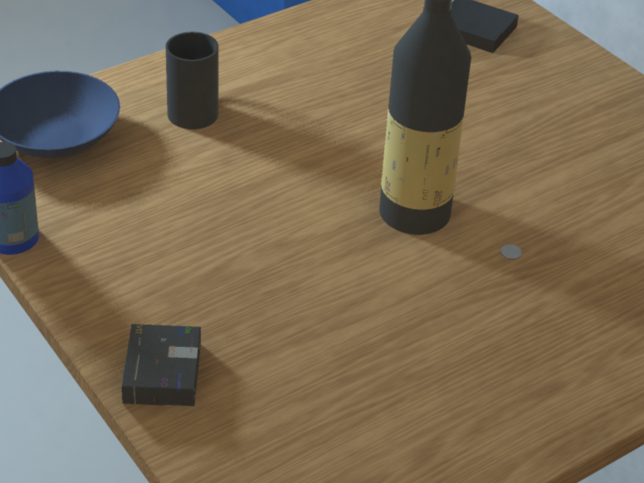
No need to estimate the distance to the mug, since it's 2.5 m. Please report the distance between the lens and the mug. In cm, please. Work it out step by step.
Distance from the camera = 250.0 cm (from the question)
Answer: 250.0 cm
